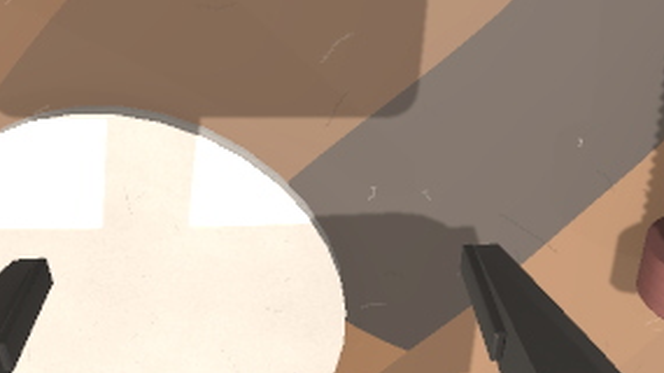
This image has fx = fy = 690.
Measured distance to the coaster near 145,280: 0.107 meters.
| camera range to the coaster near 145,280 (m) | 0.107 |
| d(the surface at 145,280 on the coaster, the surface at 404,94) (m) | 0.05 |
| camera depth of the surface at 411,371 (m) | 0.123 |
